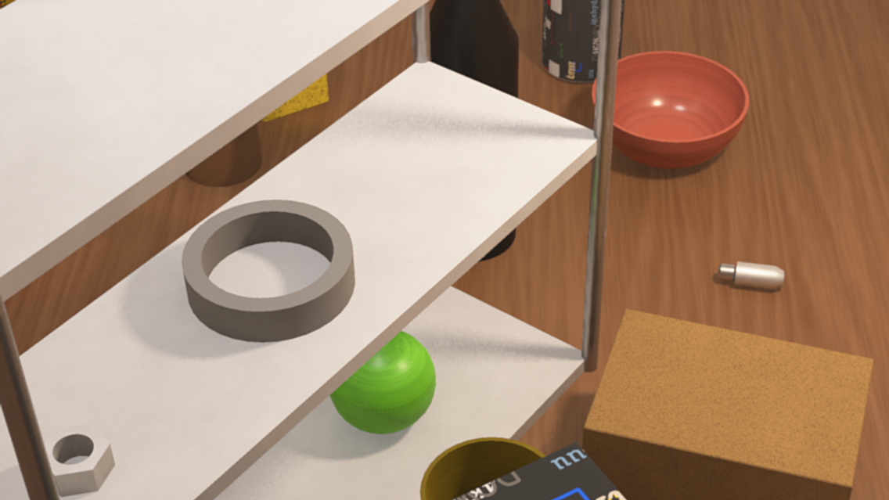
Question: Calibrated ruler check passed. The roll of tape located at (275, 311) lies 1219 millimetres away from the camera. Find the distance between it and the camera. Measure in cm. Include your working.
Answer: Distance from the camera: about 121.9 cm (your figure)
Answer: 121.9 cm
